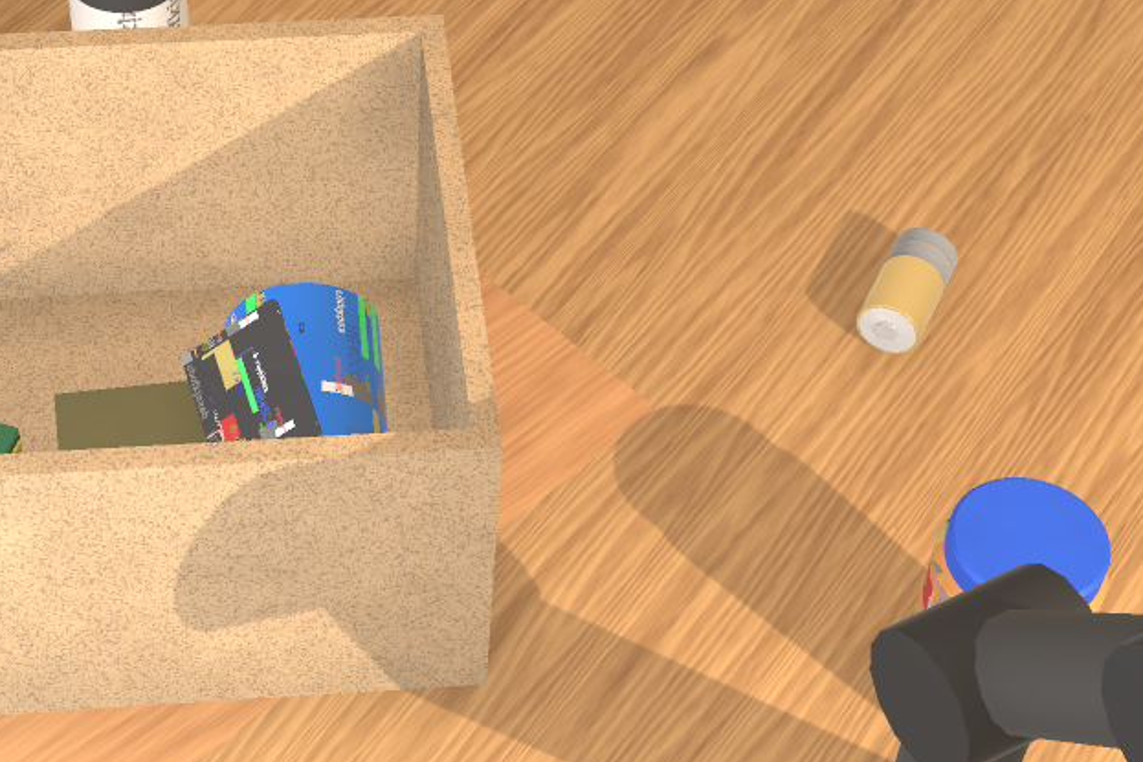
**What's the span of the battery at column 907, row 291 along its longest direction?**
The overall length of the battery at column 907, row 291 works out to 6.8cm.

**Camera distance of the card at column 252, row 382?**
The camera is separated from the card at column 252, row 382 by 106.4cm.

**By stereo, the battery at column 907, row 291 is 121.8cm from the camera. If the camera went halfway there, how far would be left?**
That would be 60.9cm.

